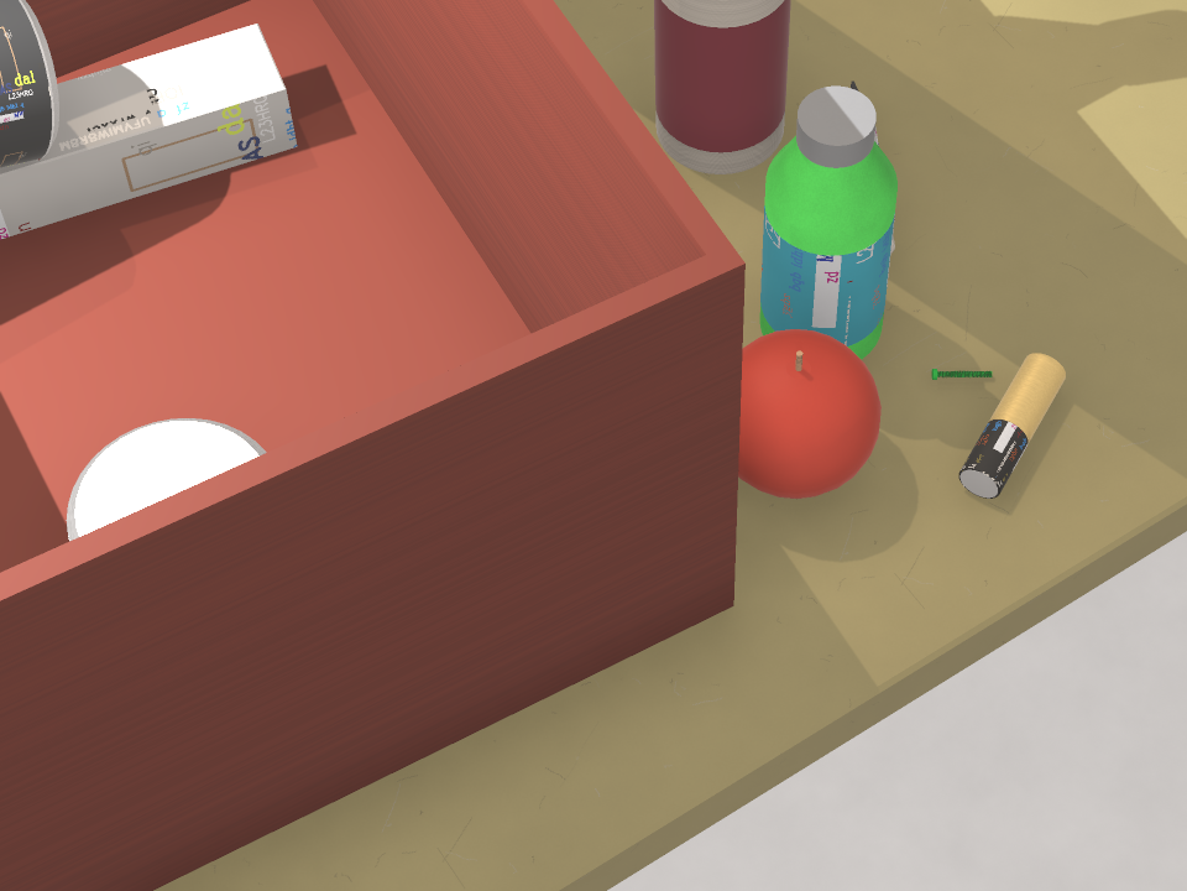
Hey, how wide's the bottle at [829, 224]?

about 0.051 metres

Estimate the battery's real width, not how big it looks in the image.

about 0.018 metres

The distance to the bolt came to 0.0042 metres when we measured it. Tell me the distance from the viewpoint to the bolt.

About 1.05 metres, going by the photo. Is 0.0042 metres a typo?

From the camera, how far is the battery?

about 1.016 metres

